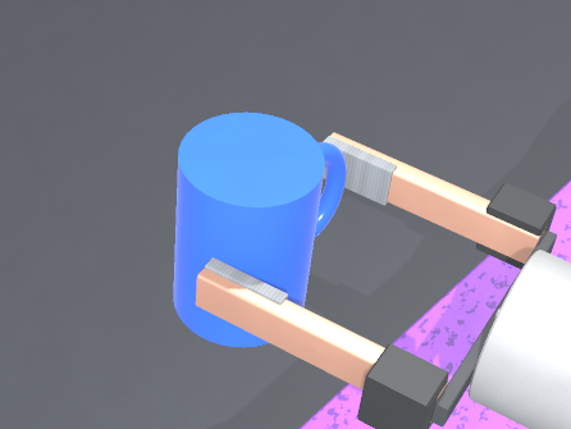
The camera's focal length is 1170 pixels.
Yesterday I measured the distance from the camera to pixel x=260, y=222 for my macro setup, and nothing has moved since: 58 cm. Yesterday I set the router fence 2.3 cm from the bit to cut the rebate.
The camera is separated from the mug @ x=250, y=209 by 57 cm.
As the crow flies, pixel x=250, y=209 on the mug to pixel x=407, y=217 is 129 cm.
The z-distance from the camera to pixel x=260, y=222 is 58 cm.
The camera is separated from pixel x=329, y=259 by 182 cm.
